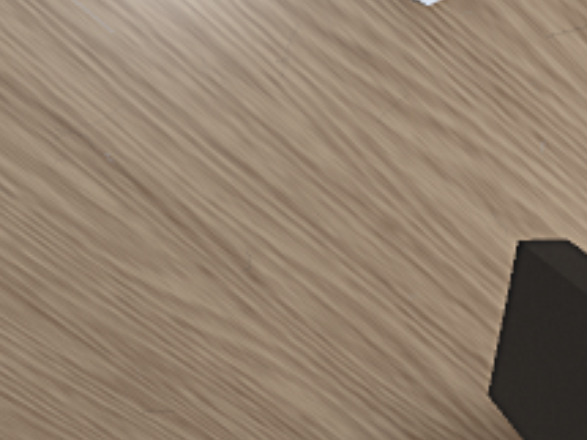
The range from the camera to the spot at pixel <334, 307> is 245 mm.
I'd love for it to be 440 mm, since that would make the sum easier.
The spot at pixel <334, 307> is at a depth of 245 mm.
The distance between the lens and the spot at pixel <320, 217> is 230 mm.
